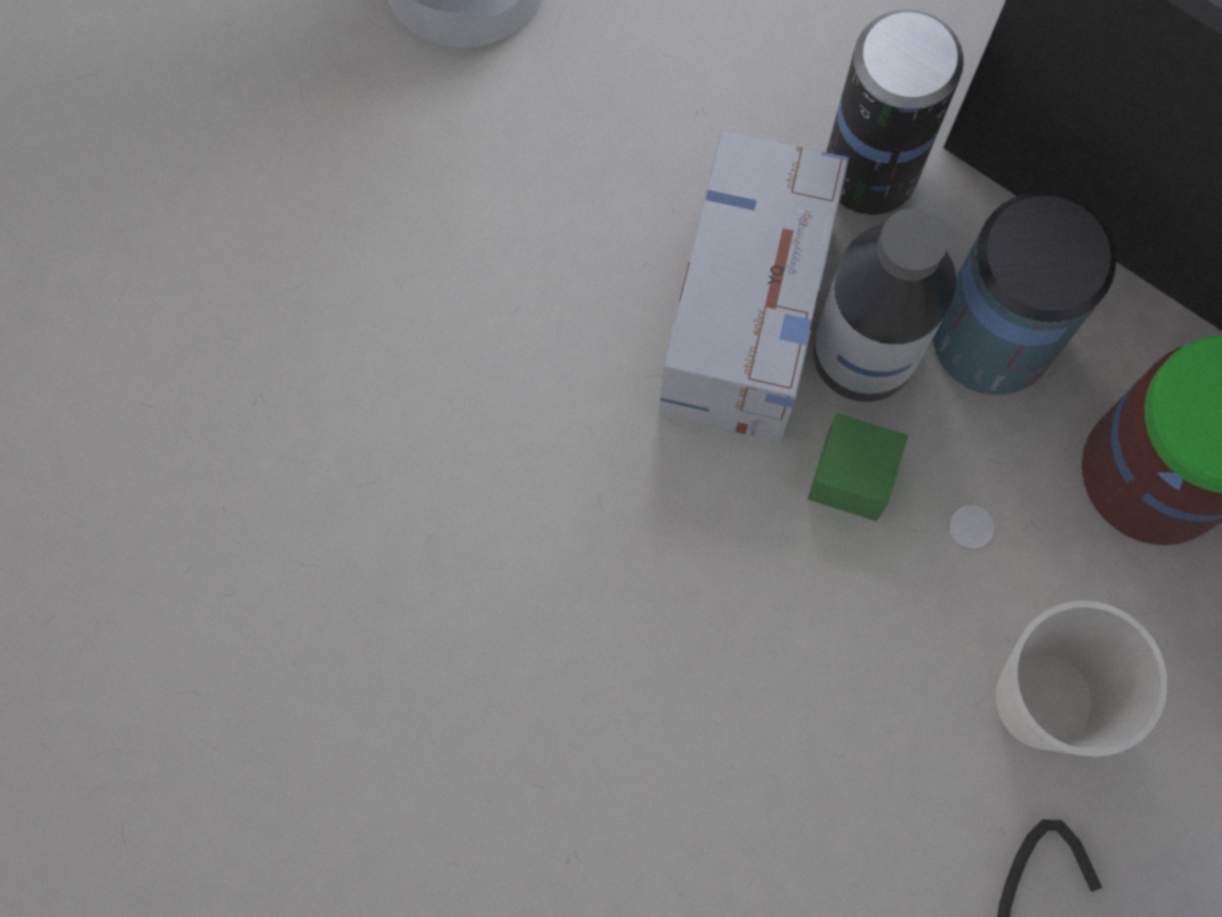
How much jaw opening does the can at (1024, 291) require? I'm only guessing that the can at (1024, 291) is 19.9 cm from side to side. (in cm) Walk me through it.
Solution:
Distance ≈ 79.2 cm
Opposite edges: (968, 252), (1074, 334)
Span in the image = √((1074 − 968)² + (334 − 252)²) = 134 px
Focal length ≈ 1660 px
Physical span = distance × span in the image ÷ focal length = 79.2 × 134 ÷ 1660 = 6.4 cm
